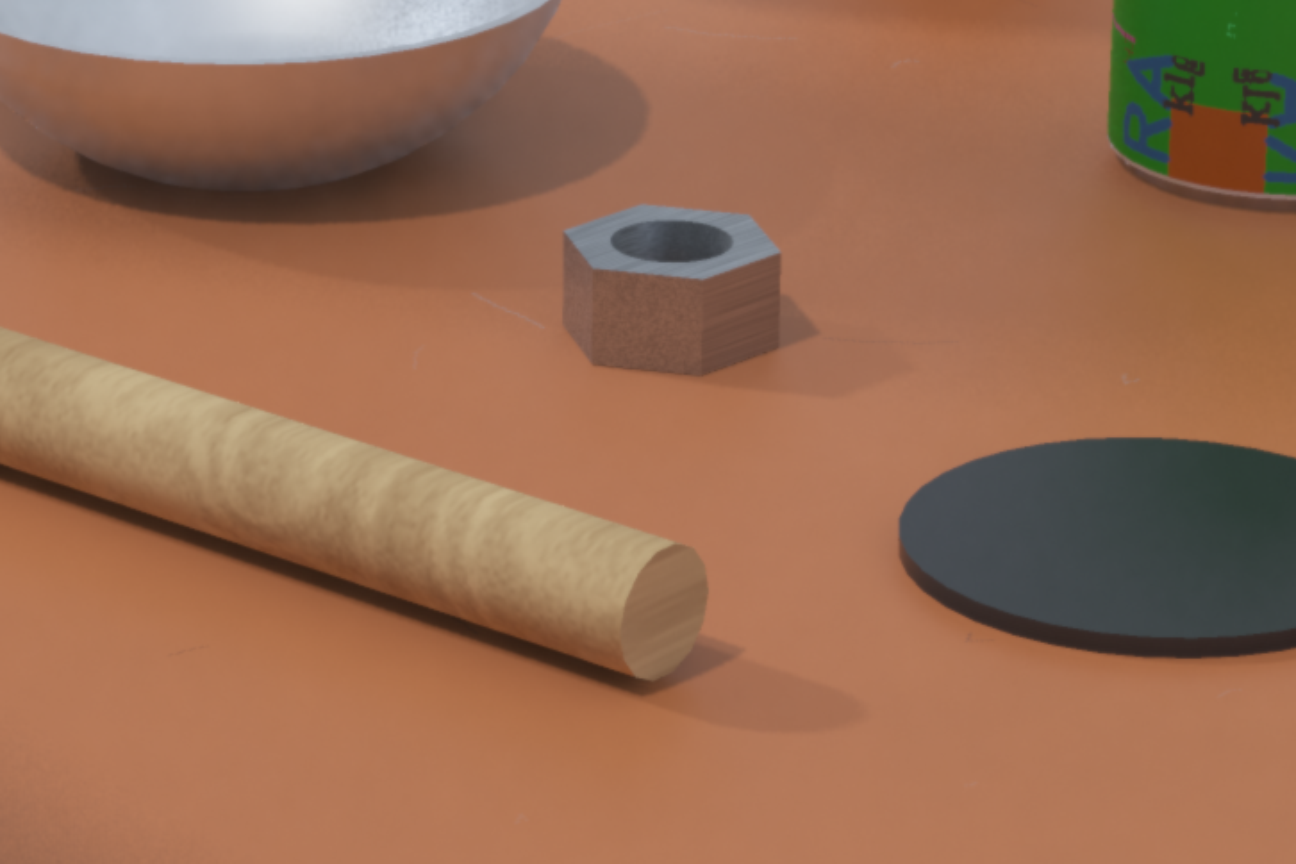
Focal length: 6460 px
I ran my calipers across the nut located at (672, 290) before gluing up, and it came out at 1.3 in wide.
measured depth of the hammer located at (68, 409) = 36.5 in
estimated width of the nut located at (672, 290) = 1.3 in
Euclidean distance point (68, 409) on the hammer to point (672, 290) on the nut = 4.1 in
